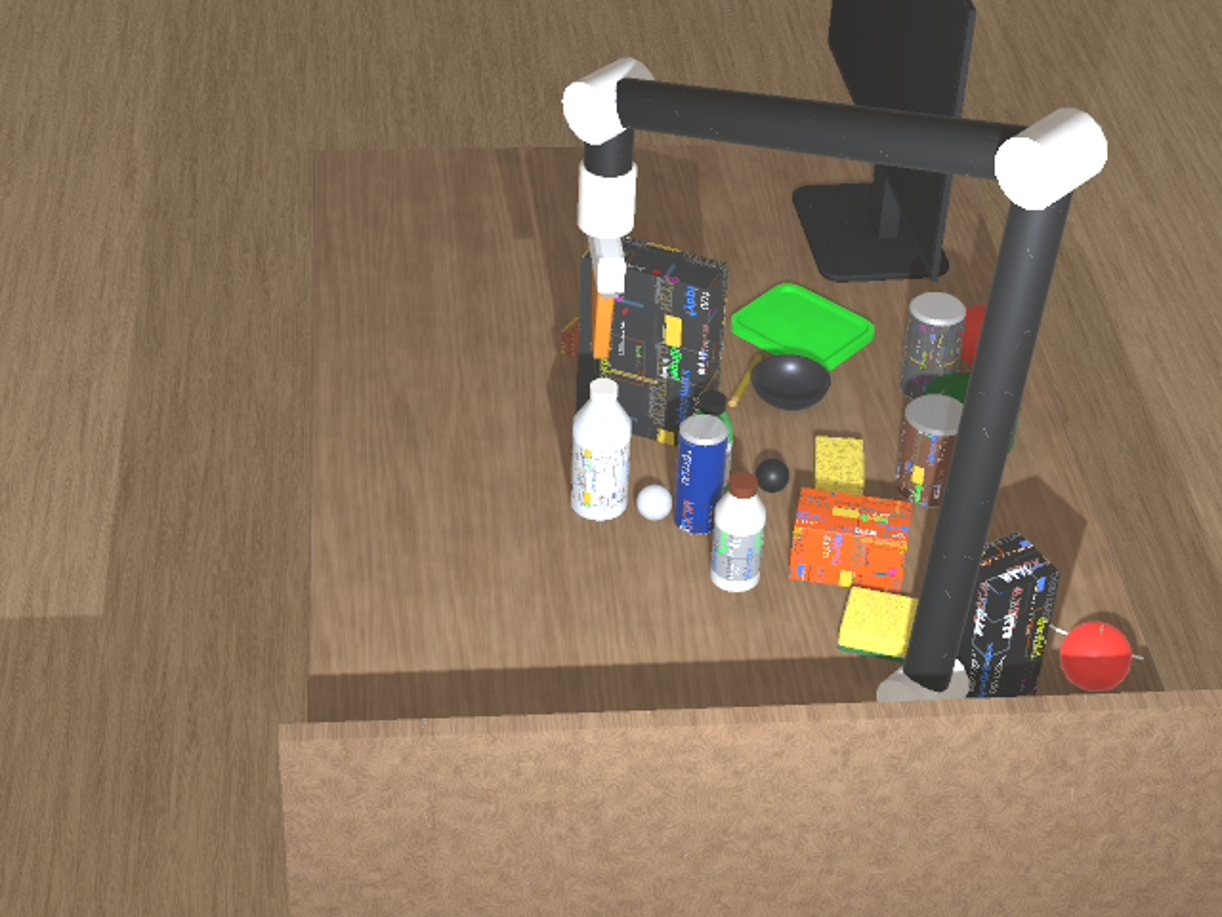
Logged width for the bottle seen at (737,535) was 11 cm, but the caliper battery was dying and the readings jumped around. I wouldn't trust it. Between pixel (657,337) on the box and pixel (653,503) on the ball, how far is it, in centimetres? approximately 19 cm
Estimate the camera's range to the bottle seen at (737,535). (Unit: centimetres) approximately 256 cm
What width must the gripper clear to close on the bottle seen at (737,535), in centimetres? approximately 5 cm
